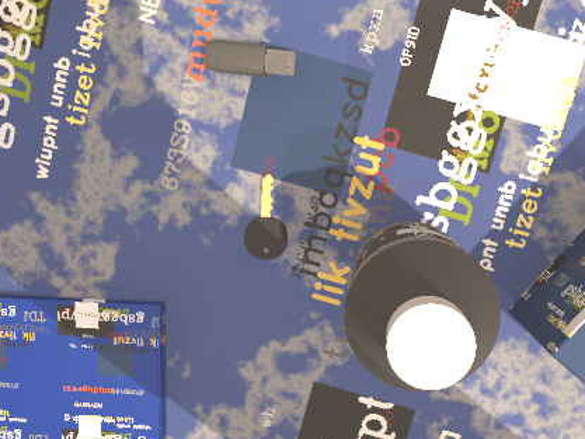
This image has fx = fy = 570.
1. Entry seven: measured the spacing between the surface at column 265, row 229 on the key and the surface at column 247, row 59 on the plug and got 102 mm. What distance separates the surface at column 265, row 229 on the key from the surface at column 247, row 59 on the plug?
102 mm
